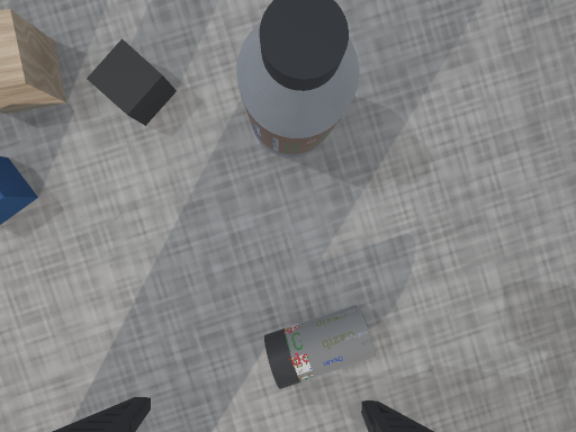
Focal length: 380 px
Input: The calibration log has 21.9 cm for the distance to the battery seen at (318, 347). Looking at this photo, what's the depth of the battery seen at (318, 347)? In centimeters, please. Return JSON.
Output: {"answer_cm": 21.9}
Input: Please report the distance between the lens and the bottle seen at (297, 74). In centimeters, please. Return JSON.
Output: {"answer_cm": 12.7}
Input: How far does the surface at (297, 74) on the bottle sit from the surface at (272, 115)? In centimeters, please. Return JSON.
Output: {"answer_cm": 3.2}
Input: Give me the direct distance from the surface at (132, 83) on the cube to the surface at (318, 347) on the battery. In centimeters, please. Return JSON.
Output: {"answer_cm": 18.3}
